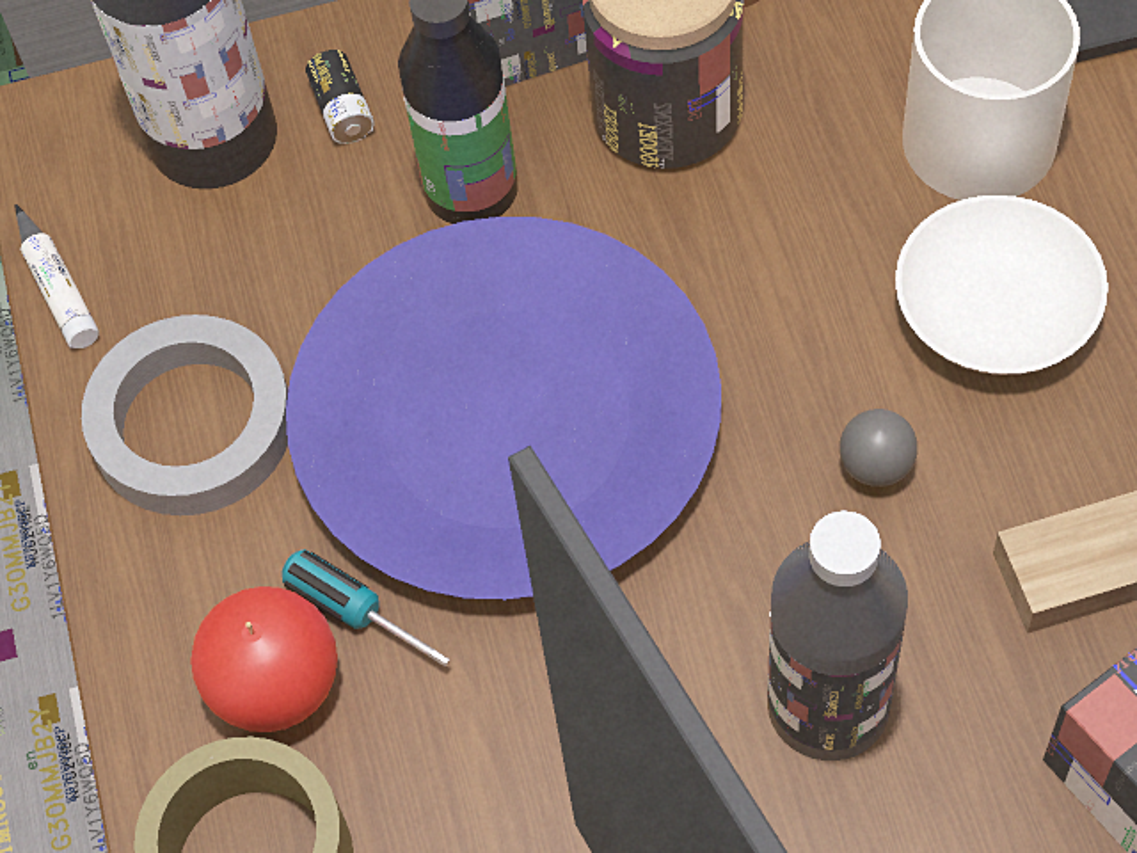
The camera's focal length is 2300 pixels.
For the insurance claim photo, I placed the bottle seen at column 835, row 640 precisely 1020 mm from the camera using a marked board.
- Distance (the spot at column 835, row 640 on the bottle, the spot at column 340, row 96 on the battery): 483 mm.
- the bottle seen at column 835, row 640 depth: 1020 mm.
